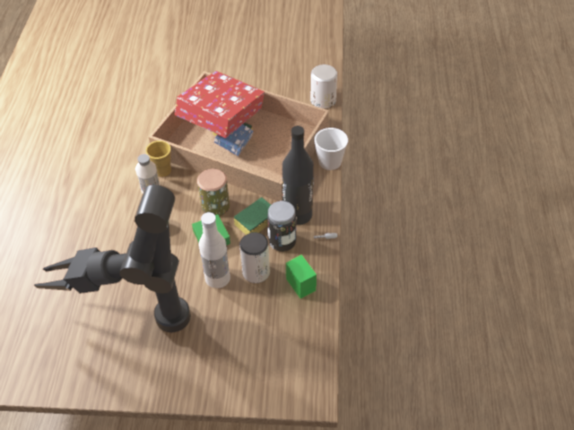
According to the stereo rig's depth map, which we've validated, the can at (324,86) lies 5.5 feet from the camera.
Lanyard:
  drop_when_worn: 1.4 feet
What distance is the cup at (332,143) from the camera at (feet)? Approx. 5.3 feet.
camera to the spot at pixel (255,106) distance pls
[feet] Approx. 5.4 feet.
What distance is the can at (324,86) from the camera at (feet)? 5.5 feet.
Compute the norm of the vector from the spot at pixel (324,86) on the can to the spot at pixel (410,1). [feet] Approx. 5.4 feet.
